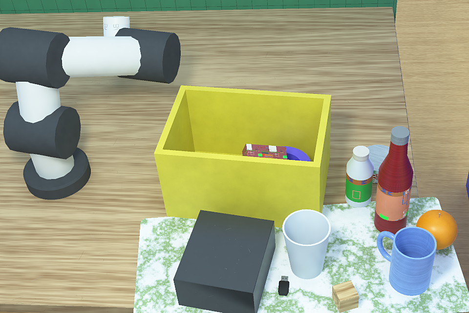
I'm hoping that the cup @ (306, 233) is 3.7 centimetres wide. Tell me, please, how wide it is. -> 7.3 centimetres.
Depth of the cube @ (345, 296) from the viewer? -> 121.1 centimetres.
